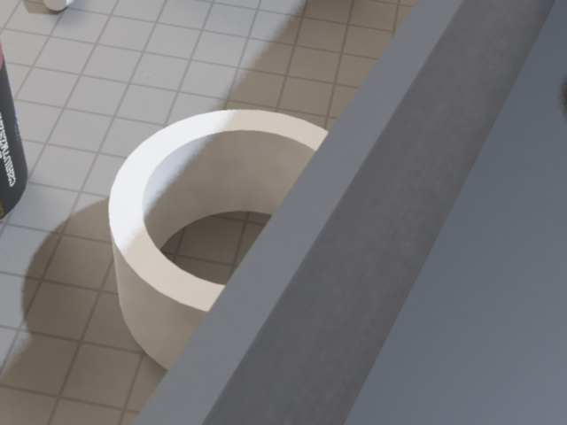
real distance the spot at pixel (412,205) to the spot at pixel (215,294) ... 75 millimeters
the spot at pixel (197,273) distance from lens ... 375 millimeters
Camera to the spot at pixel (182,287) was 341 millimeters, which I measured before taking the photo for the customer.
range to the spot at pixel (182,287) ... 341 millimeters
